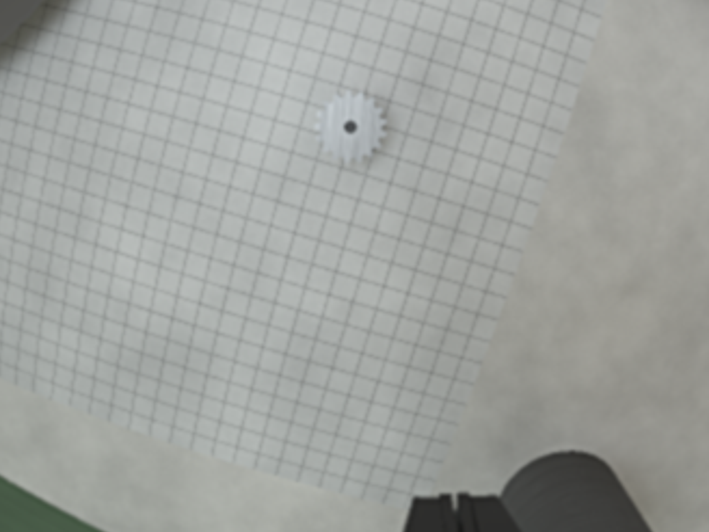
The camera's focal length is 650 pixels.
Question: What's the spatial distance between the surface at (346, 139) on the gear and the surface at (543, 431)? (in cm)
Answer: 17.2 cm

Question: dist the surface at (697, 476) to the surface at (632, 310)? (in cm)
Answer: 11.4 cm

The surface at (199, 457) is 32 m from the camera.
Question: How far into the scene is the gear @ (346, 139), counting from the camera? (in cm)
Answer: 26.6 cm

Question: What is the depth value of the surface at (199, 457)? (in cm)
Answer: Roughly 31.8 cm. The 32 m figure must have the wrong number or unit.

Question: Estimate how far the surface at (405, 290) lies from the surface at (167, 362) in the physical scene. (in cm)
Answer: 12 cm

